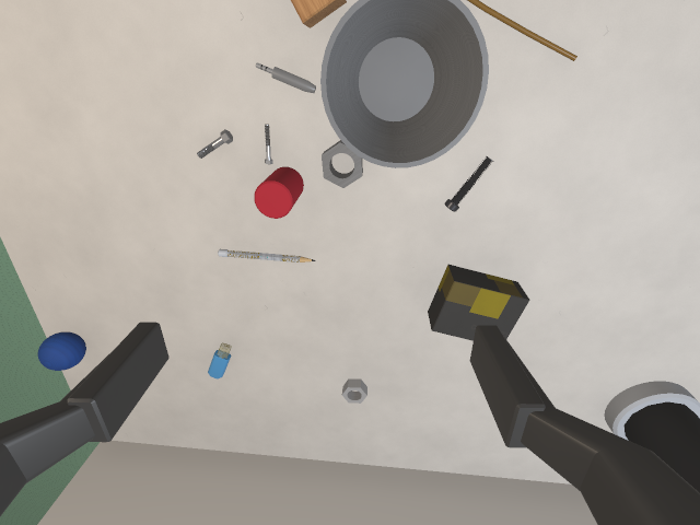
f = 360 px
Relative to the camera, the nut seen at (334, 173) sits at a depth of 0.298 metres.
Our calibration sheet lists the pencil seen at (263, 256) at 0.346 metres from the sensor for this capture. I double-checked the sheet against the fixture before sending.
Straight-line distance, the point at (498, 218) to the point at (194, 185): 0.276 metres.
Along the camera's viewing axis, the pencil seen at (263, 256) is 0.346 metres out.
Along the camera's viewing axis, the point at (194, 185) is 0.325 metres out.
